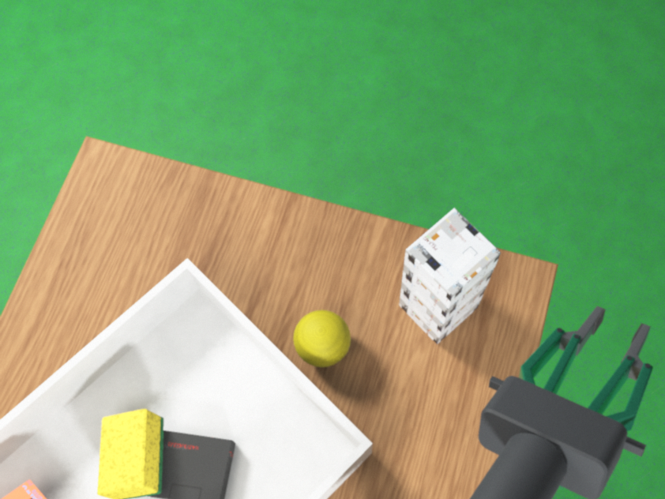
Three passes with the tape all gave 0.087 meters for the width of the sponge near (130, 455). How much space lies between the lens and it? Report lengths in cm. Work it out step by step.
Physical size = 8.7 cm (as stated)
Endpoints: (100, 454), (162, 456)
Apparent size = √((162 - 100)² + (456 - 454)²) = 62 px
Focal length ≈ 790 px
Depth = focal length × physical size / apparent size = 790 × 8.7 / 62 = 110.9 cm
